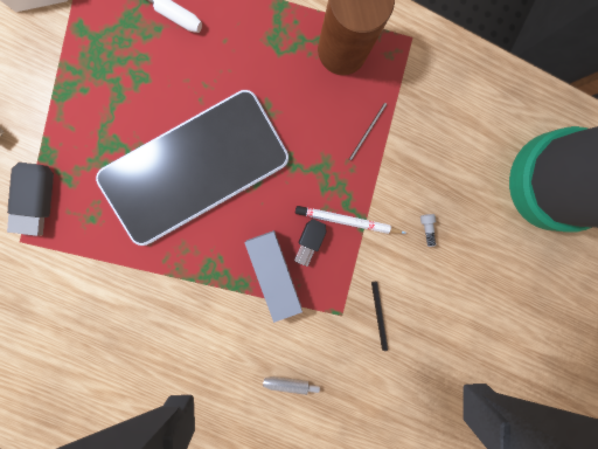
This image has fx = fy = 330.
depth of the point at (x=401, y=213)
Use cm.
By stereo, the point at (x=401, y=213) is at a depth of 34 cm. 34
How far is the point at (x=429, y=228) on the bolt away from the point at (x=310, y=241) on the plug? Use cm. 11.9
